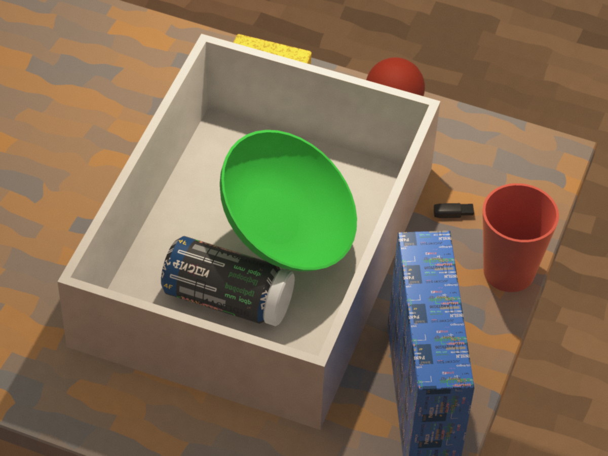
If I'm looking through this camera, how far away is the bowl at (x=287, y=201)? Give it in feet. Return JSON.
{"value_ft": 6.5}

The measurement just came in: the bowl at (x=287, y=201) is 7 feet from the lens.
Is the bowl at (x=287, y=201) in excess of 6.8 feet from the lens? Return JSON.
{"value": true}

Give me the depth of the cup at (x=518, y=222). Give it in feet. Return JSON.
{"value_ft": 7}

